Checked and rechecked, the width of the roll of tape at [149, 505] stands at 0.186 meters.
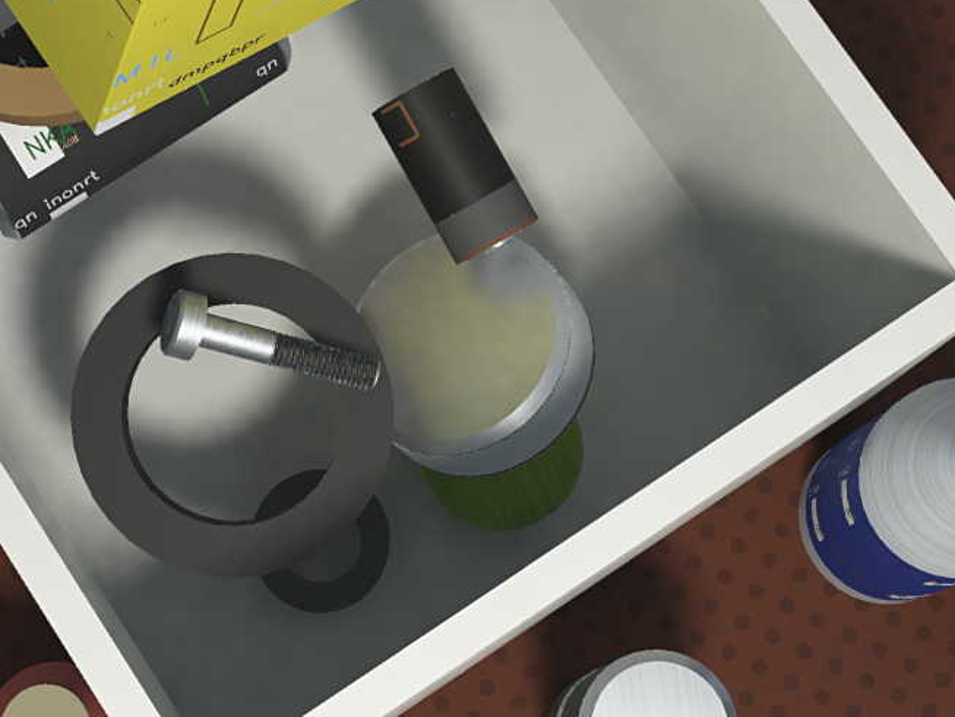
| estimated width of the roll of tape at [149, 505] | 0.186 meters |
